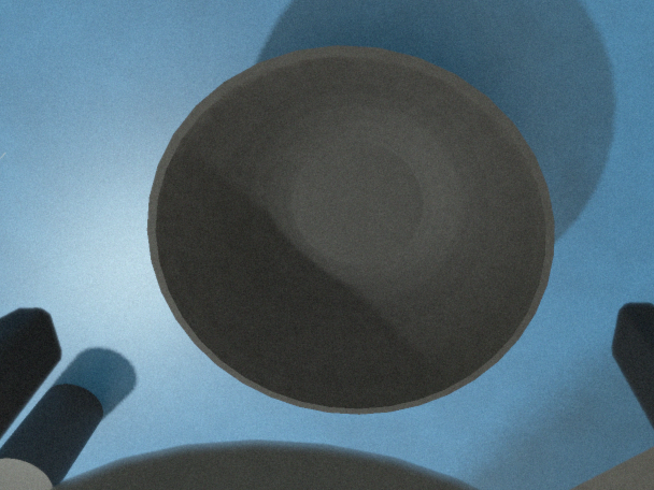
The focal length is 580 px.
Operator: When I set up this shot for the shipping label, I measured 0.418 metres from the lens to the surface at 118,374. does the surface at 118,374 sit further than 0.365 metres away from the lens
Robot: yep
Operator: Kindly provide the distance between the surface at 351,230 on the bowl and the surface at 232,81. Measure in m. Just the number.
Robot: 0.127
